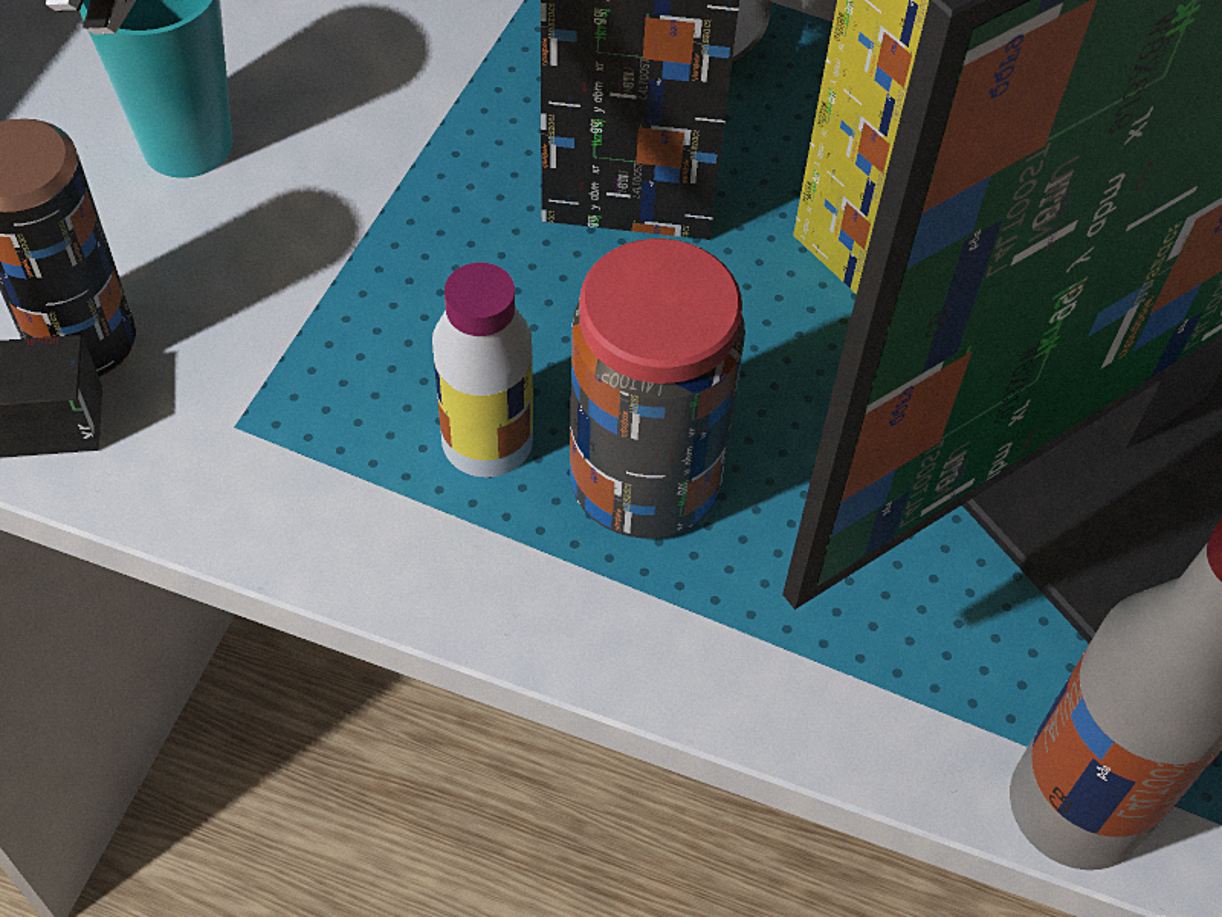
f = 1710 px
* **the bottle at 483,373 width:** 4.2cm
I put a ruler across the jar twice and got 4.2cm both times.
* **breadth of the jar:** 4.2cm
